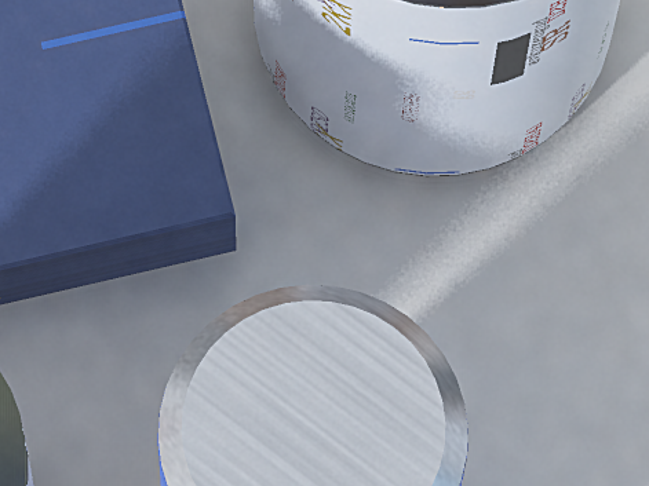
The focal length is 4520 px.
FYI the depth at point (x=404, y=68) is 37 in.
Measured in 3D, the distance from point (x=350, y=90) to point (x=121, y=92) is 2.1 in.
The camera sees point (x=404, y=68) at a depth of 37 in.
